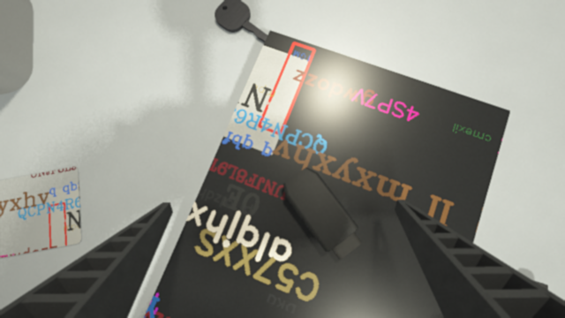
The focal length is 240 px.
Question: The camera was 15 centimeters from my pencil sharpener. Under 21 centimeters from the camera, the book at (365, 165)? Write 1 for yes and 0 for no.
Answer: 1

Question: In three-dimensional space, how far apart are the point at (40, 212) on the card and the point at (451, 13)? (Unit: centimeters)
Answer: 33 centimeters.

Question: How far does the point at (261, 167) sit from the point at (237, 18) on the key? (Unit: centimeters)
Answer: 12.2 centimeters.

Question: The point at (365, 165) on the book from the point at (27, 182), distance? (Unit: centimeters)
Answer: 23.2 centimeters.

